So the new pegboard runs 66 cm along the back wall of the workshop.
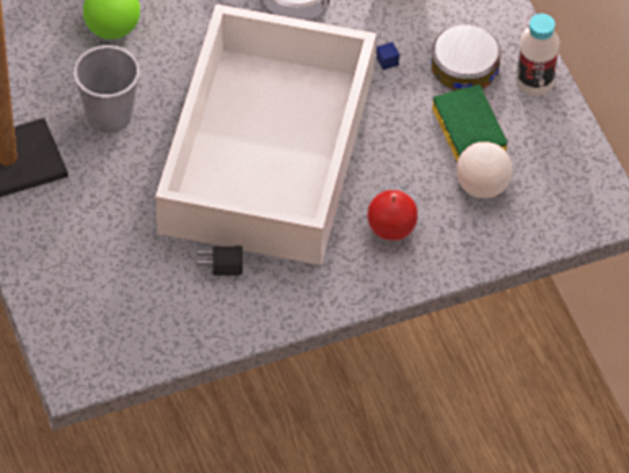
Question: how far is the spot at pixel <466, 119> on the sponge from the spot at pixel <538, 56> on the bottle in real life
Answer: 12 cm.

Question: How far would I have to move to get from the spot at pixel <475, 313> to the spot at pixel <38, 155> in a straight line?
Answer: 118 cm.

